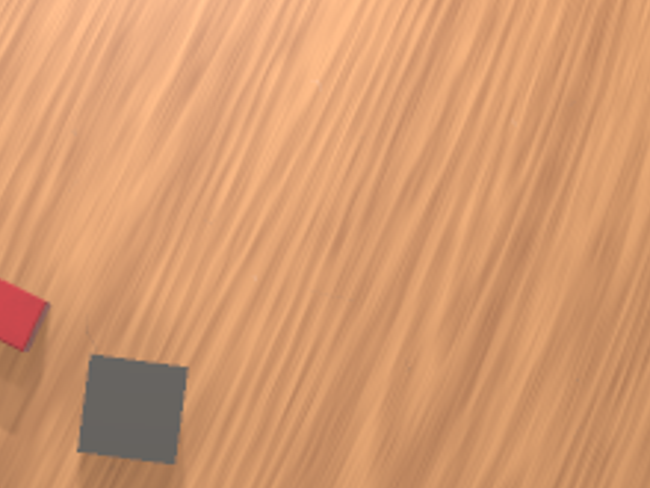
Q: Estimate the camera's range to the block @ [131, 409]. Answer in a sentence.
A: The range from the camera to the block @ [131, 409] is 36.4 cm.
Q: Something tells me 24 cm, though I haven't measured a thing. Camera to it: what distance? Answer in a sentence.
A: Measured from the camera, the block @ [131, 409] is 36.4 cm away.
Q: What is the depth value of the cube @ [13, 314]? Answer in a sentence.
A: The camera sees the cube @ [13, 314] at a depth of 37.5 cm.
